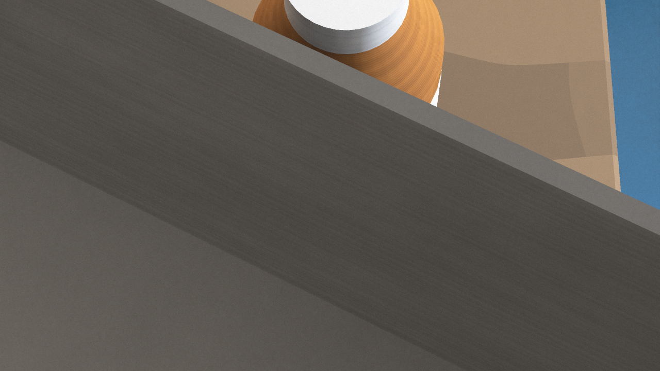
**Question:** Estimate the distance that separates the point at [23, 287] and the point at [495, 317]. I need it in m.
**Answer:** Approximately 0.152 meters

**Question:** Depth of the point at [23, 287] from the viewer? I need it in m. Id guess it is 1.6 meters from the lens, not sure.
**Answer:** Approximately 0.442 meters

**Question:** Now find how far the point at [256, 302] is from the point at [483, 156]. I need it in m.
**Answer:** Approximately 0.175 meters

